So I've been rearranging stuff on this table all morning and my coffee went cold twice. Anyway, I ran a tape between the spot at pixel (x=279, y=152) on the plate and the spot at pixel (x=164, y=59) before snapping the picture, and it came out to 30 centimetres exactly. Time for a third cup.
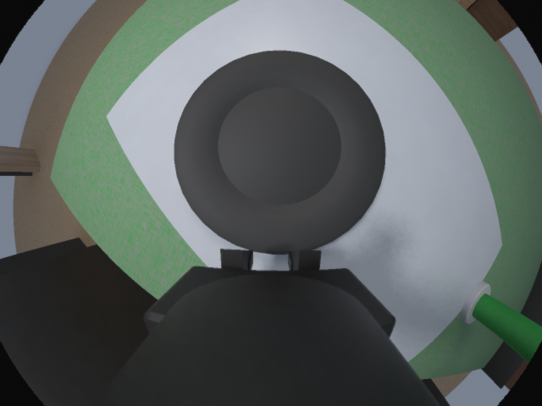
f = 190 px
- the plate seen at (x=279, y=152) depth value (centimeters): 25
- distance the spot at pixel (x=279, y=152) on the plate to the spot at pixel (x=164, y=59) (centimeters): 30
